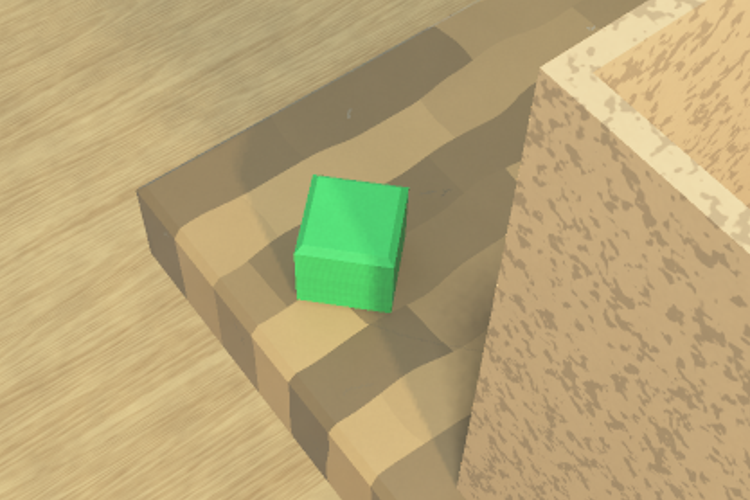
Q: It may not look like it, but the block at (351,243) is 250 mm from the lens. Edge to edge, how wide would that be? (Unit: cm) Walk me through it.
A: Depth = 25.0 cm (given)
Endpoints: (298, 235), (401, 250)
Size in the image = √((401 − 298)² + (250 − 235)²) = 104 px
Focal length ≈ 1240 px
Actual size = depth × size in the image ÷ focal length = 25.0 × 104 ÷ 1240 = 2.1 cm
